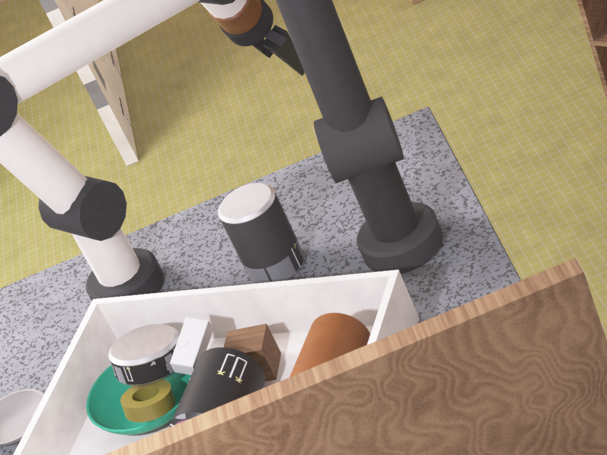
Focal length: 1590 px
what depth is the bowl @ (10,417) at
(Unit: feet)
about 6.3 feet
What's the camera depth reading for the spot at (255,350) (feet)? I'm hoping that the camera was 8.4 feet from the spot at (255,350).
about 5.9 feet
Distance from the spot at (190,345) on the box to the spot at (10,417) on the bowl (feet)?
about 0.9 feet
